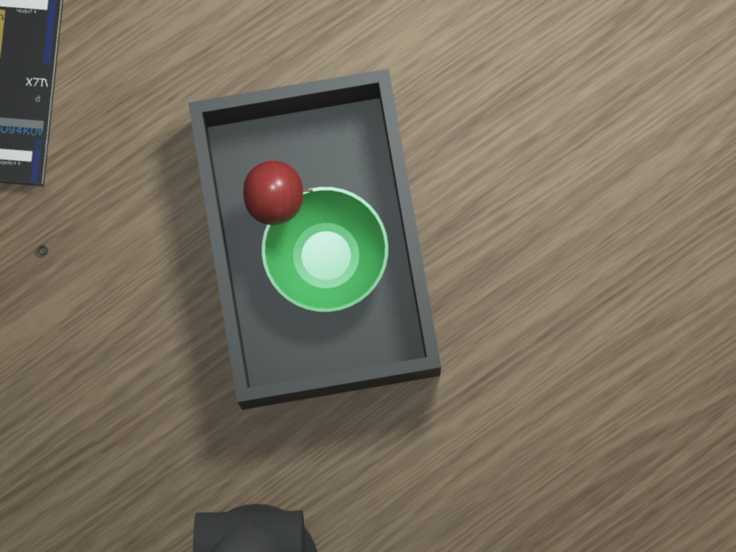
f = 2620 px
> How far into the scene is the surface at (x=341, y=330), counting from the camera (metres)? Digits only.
2.6
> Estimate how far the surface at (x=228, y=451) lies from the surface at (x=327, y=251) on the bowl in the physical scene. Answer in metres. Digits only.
0.2
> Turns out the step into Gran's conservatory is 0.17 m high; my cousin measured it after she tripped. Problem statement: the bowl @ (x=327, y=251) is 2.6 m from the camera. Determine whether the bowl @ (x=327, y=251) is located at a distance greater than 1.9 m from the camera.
yes
